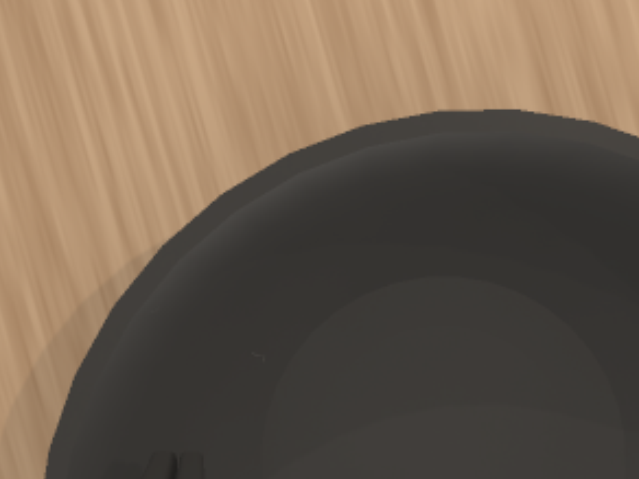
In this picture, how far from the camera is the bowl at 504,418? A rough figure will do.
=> 17 cm
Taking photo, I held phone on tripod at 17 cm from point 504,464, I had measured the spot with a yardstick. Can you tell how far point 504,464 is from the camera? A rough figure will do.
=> 17 cm
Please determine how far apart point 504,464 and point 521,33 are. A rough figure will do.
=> 8 cm
